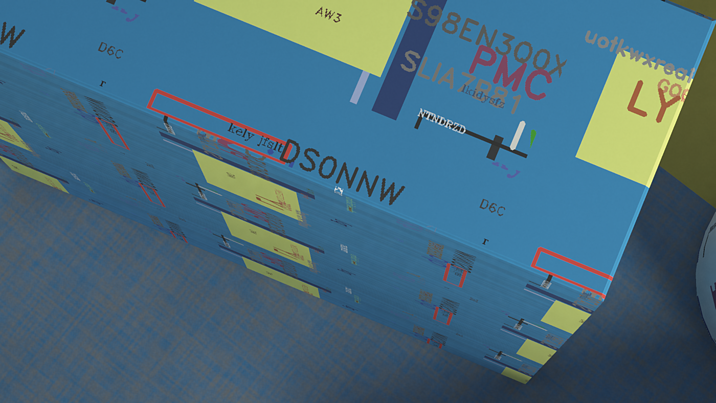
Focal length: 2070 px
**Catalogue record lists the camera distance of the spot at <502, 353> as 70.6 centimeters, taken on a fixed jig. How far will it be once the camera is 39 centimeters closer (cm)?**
31.6 centimeters.

